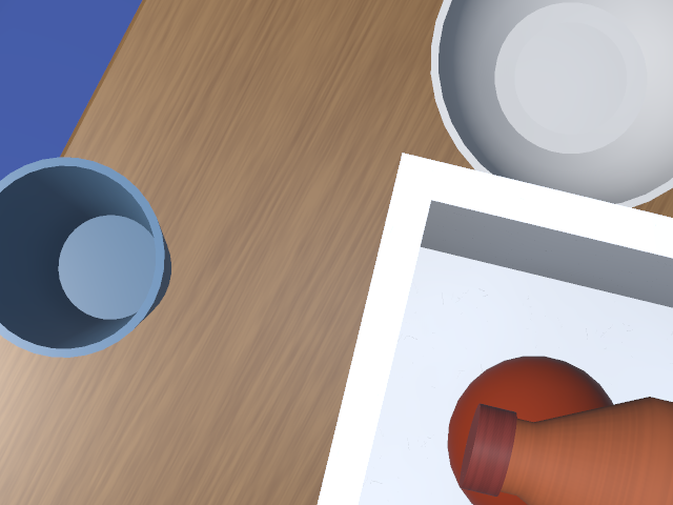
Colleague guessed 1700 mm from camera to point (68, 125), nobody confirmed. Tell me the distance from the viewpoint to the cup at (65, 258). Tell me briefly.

Looks like 609 mm.

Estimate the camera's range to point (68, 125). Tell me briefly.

1508 mm.

